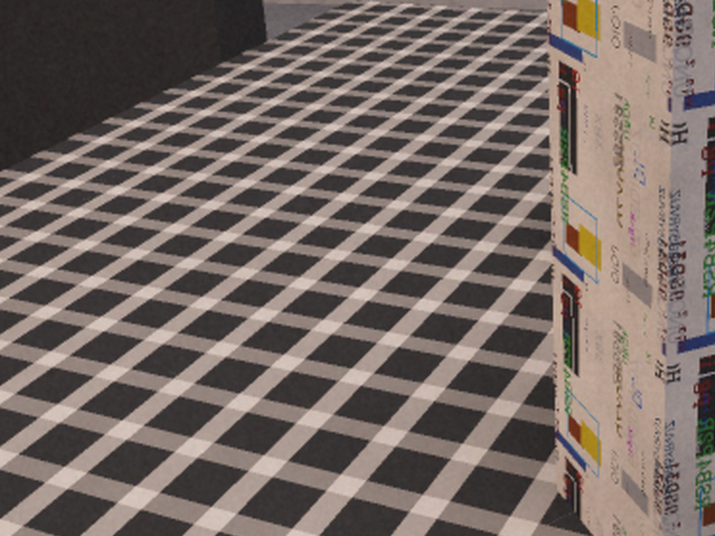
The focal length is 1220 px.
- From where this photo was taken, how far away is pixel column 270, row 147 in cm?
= 71.1
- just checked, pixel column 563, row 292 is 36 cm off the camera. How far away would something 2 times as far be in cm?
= 72
